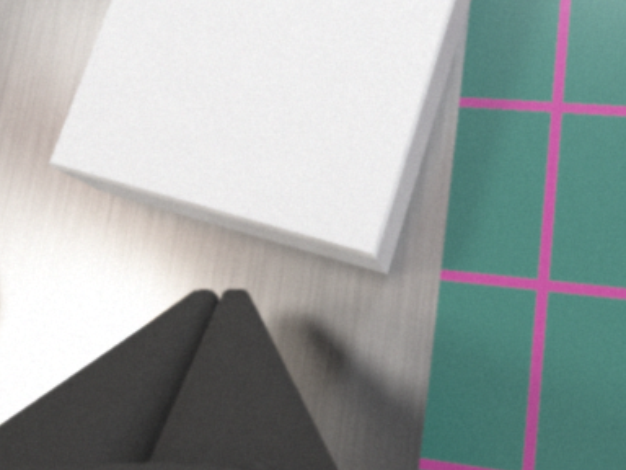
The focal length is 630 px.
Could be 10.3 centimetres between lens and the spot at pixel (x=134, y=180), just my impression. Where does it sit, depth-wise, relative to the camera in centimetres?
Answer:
The spot at pixel (x=134, y=180) is at a depth of 14.2 centimetres.
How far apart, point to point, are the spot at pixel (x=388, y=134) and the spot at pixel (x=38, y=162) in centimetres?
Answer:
A string stretched from the spot at pixel (x=388, y=134) to the spot at pixel (x=38, y=162) would measure 10.1 centimetres.
